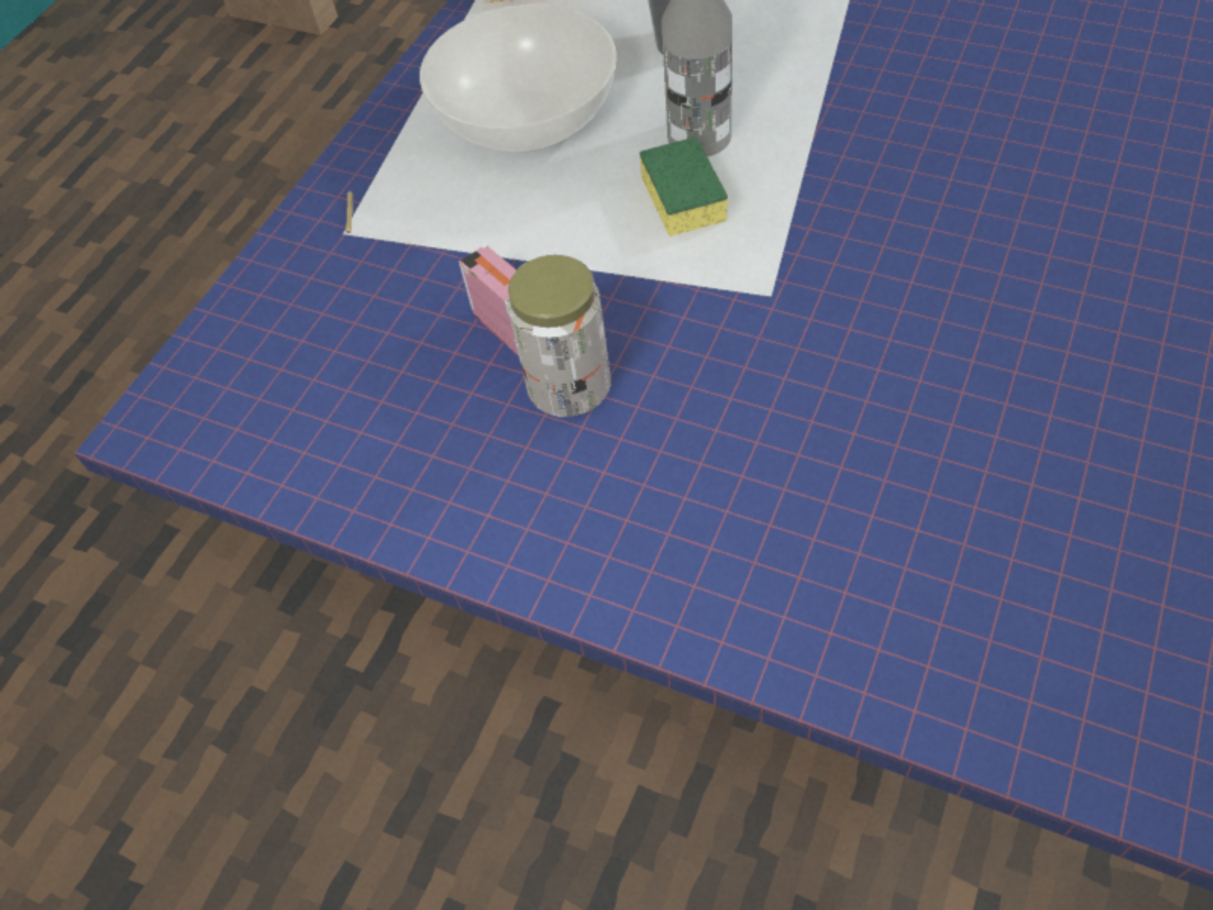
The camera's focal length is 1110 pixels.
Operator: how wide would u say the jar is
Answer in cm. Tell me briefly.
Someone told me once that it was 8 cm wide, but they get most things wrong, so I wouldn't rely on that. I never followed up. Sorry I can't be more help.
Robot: Something like 6.7 cm.
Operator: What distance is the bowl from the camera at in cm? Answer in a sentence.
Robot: Its depth is about 116.6 cm.
